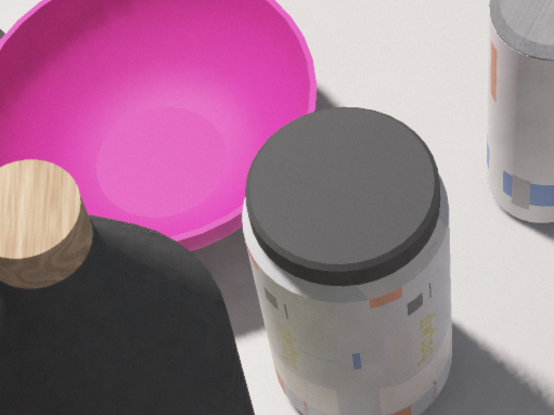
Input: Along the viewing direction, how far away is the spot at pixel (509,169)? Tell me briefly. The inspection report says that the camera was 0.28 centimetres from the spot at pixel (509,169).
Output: About 73.3 centimetres, going by the photo. Is 0.28 centimetres a typo?
